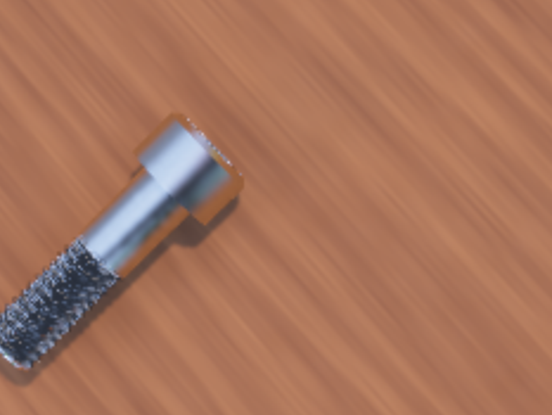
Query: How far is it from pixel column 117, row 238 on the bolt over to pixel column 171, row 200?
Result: 10 millimeters.
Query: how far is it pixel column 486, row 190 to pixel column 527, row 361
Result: 26 millimeters.
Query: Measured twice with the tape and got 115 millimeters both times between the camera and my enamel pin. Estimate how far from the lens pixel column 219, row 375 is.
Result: 182 millimeters.
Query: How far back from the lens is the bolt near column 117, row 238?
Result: 173 millimeters.
